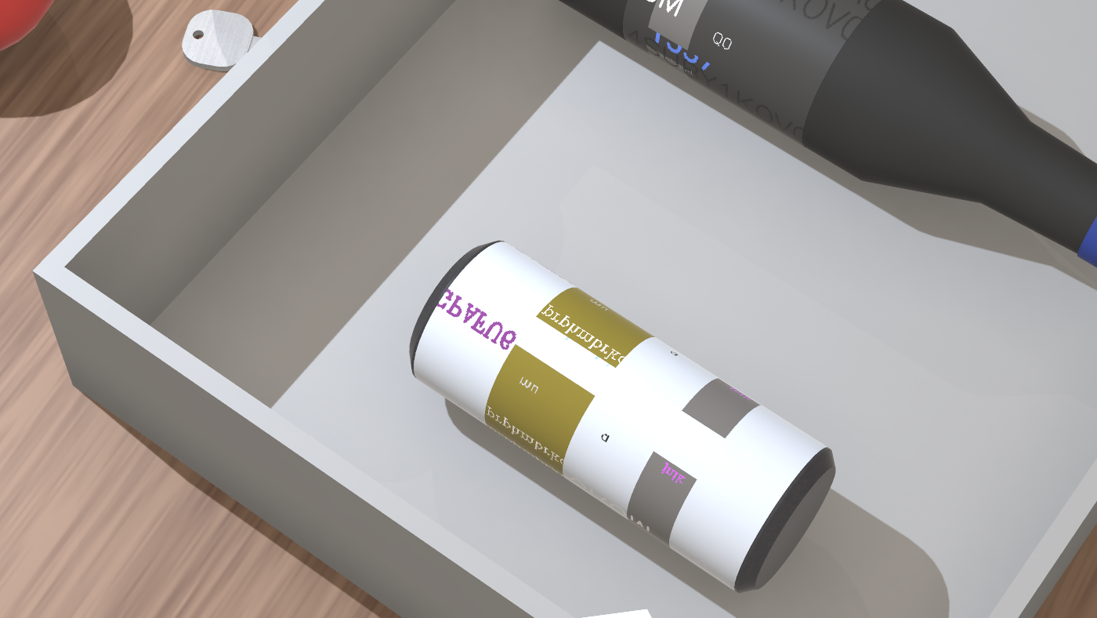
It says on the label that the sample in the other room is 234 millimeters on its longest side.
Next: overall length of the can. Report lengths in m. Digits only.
0.138

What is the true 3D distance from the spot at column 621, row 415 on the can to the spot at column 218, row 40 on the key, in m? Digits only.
0.232

